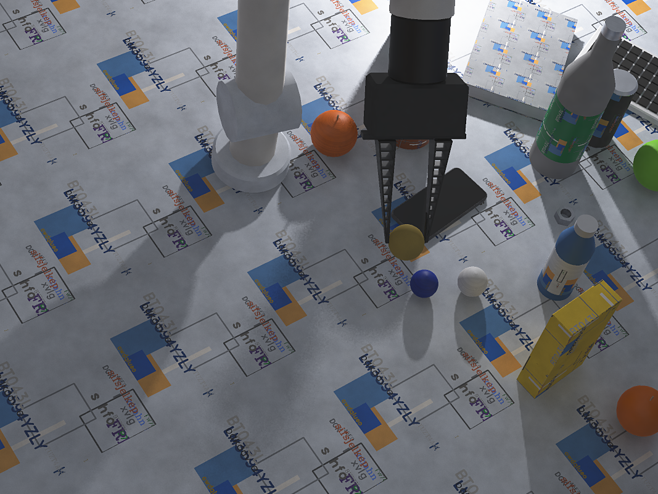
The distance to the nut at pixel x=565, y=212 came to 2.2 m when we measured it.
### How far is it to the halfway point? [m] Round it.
That comes to 1.1 m.

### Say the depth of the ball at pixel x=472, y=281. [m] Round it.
2 m from the camera.

